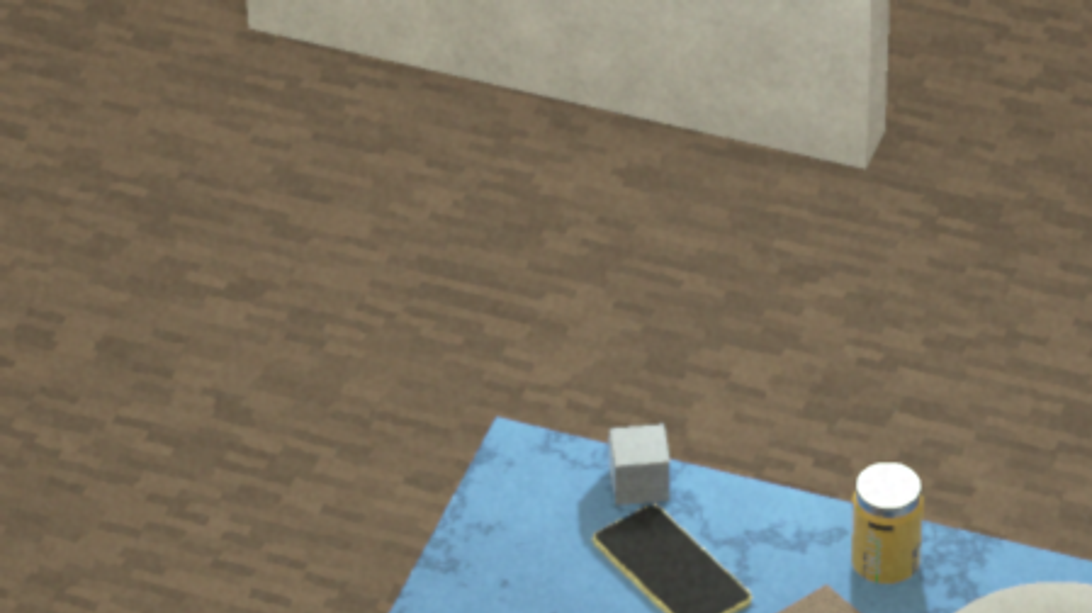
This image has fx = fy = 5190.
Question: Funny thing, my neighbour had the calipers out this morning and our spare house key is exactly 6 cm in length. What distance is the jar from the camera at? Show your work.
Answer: True size ~ 11.0 cm
Edges: (884, 582), (889, 466)
Size in the image = sqrt((889 - 884)**2 + (582 - 466)**2) = 116 px
Depth = focal length * true size / size in the image = 5190 * 11.0 / 116 = 492.2 cm
